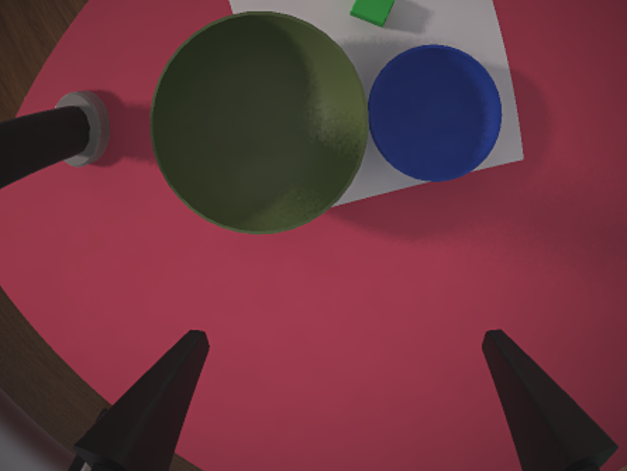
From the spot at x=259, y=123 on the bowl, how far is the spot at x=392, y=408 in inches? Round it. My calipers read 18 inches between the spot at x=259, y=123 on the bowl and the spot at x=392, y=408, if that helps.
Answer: 18 inches
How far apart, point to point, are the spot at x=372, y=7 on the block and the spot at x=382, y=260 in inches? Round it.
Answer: 10 inches
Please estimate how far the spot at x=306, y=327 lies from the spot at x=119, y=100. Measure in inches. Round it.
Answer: 14 inches
